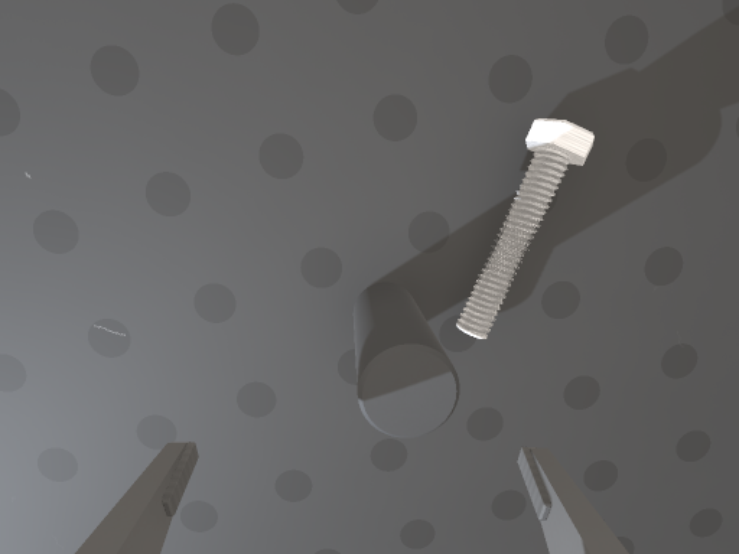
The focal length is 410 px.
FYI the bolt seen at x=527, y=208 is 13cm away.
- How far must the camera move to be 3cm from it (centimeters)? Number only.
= 10
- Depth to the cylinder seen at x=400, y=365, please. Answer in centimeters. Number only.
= 8.8
